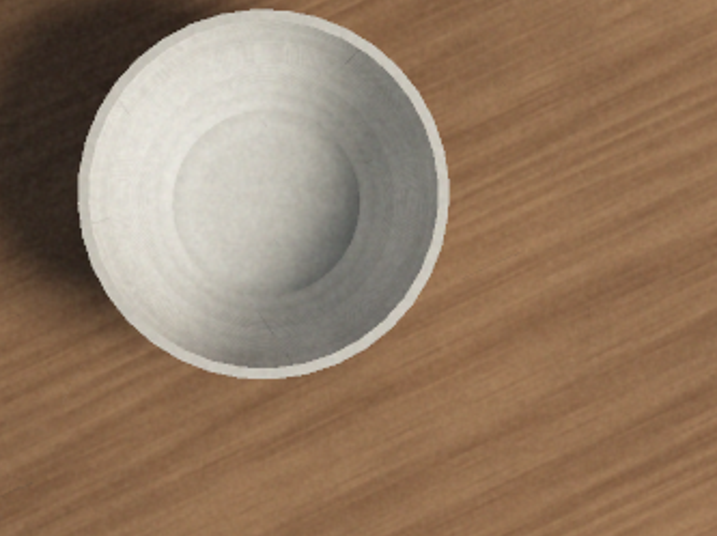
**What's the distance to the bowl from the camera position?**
0.865 meters

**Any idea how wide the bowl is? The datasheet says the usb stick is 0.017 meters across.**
0.103 meters

